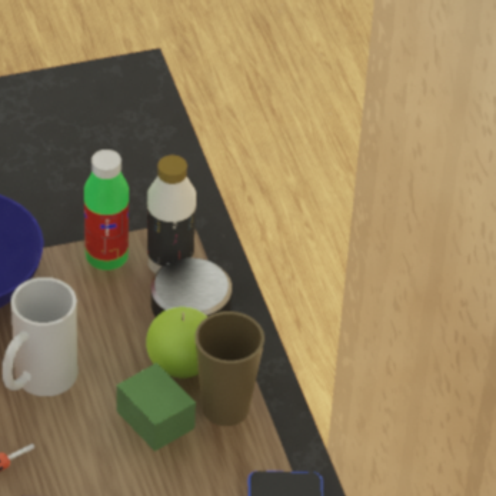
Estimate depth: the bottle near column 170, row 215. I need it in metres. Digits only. 2.45
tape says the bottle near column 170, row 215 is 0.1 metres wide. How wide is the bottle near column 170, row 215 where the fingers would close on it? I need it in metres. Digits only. 0.1
